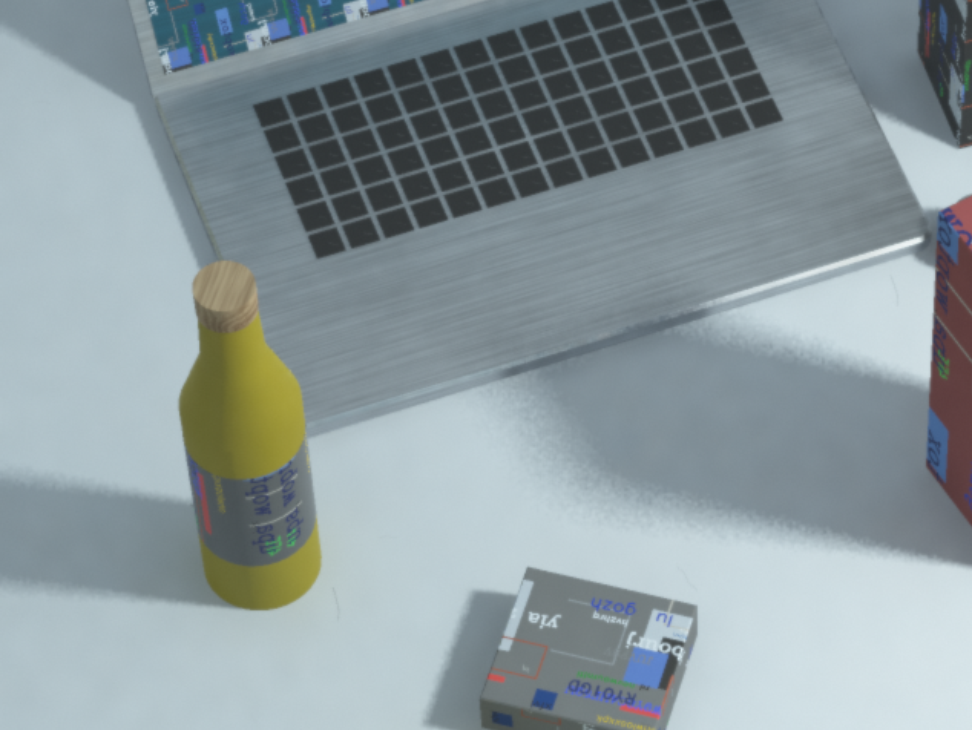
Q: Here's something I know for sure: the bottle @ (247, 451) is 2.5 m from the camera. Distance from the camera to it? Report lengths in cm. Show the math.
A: Depth = 250.0 cm (as stated)
So the depth is 250.0 cm.
